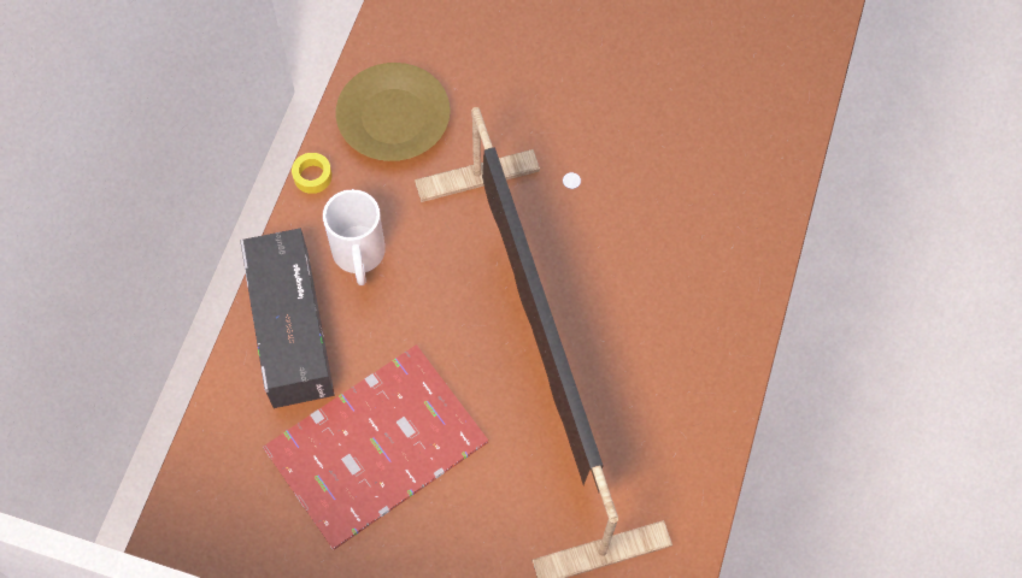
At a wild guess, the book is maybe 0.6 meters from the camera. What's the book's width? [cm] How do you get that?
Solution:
Depth: about 161.2 cm
Endpoints: (341, 394), (410, 495)
Apparent size = sqrt((410 - 341)^2 + (495 - 394)^2) = 122 px
Focal length: about 1360 px
Real size = depth * apparent size / focal length = 161.2 * 122 / 1360 = 14.5 cm
